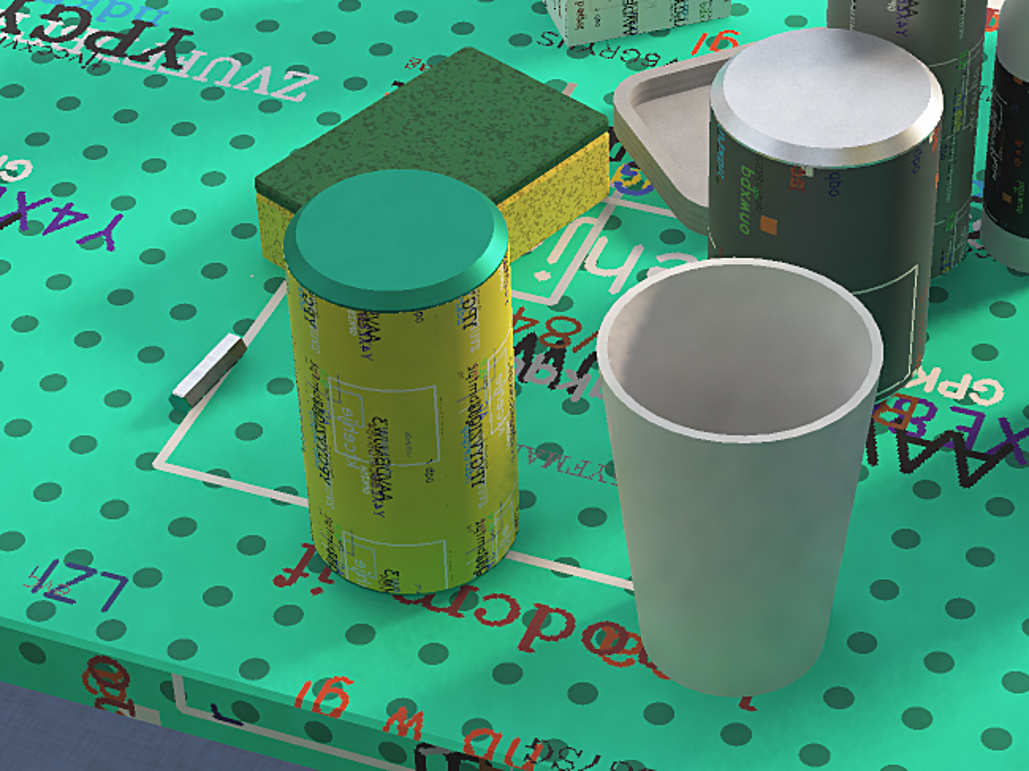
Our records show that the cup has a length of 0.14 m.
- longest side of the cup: 0.14 m
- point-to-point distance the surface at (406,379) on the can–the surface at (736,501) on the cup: 0.12 m
